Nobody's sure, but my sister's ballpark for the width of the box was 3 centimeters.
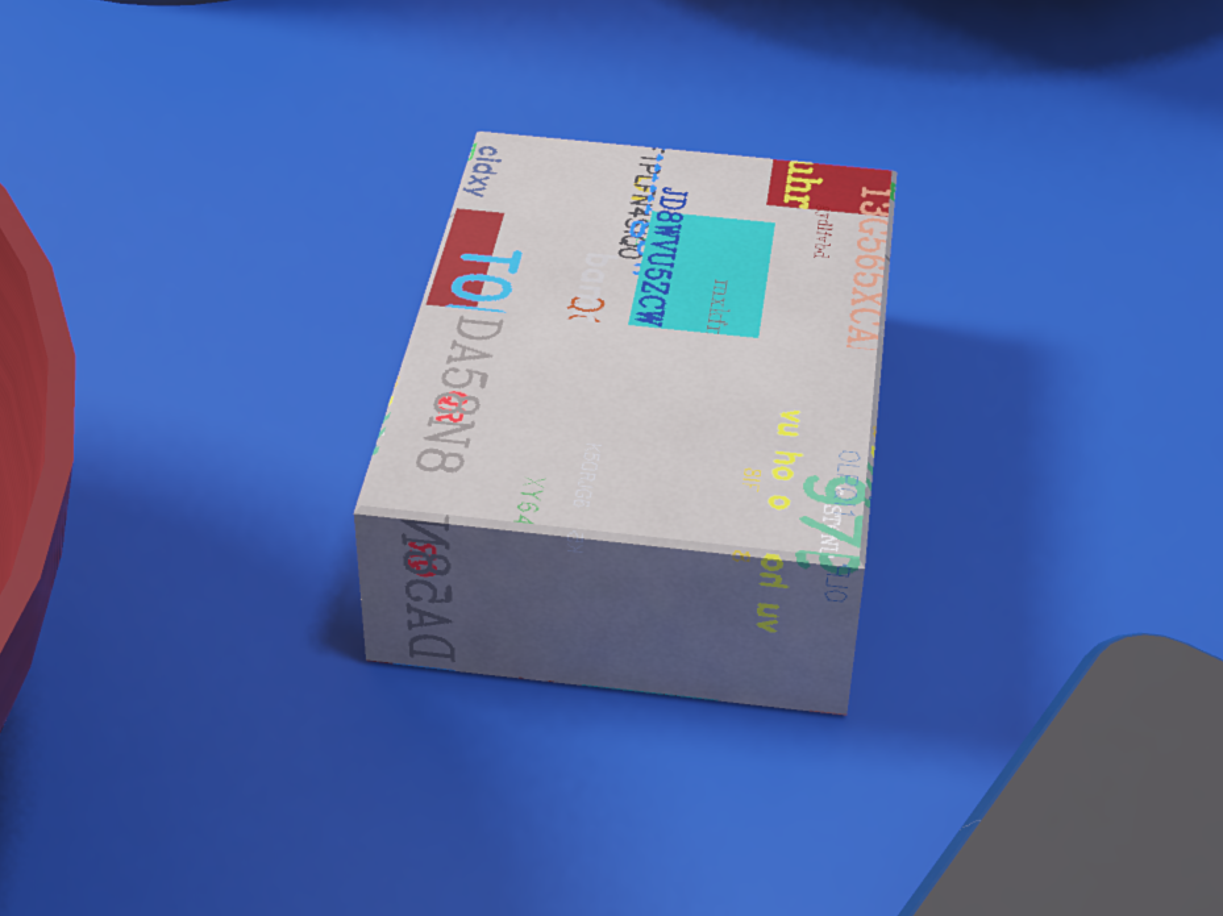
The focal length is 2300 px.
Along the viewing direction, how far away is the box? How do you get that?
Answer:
Physical size ≈ 6.4 cm
Edges: (391, 397), (874, 443)
Size in the image = √((874 − 391)² + (443 − 397)²) = 485 px
Depth = focal length × physical size ÷ size in the image = 2300 × 6.4 ÷ 485 = 30.4 cm
